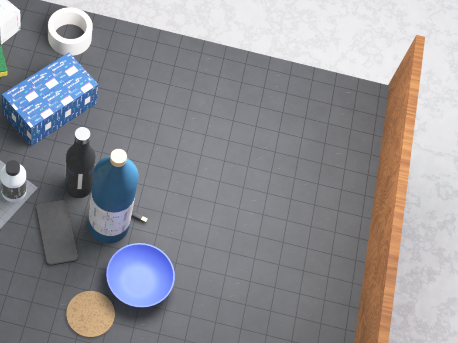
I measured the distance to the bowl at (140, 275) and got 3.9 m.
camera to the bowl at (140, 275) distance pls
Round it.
3.9 m
